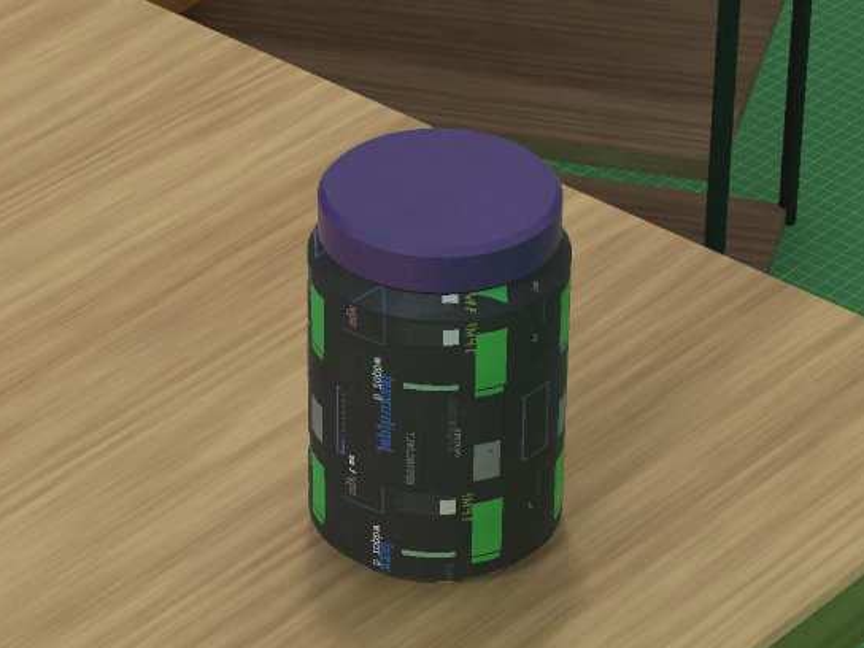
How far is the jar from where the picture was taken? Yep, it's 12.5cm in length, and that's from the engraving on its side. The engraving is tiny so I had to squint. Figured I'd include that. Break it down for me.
Actual span = 12.5 cm (your figure)
Edge pixels: (439, 129), (439, 582)
Span in pixels = 582 - 129 = 453 px
Focal length: about 3990 px
Depth = focal length * actual span / span in pixels = 3990 * 12.5 / 453 = 110.1 cm
